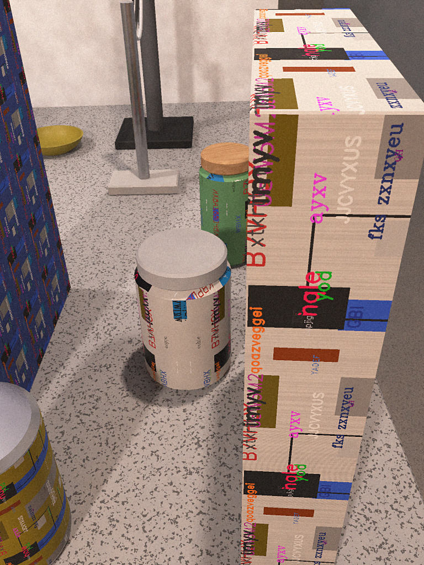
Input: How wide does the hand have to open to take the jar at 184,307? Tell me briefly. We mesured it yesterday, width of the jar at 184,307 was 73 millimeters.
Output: 73 millimeters
